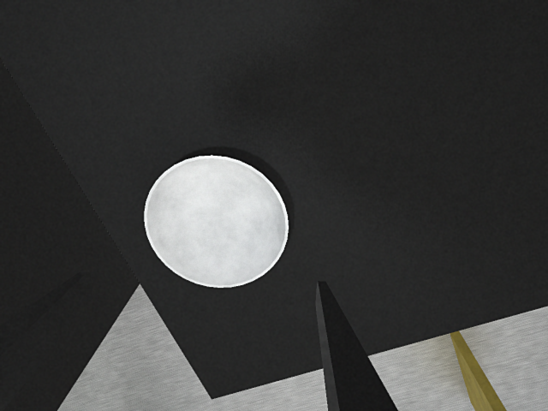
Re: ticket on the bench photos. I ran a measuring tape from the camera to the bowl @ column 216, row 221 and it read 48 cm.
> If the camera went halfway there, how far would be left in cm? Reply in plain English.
Going by the figure you gave, it's 24 cm.
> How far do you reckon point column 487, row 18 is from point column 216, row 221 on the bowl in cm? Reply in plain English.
It comes to 36.6 cm.
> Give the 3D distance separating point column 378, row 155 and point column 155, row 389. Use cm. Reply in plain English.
I get 176 cm.
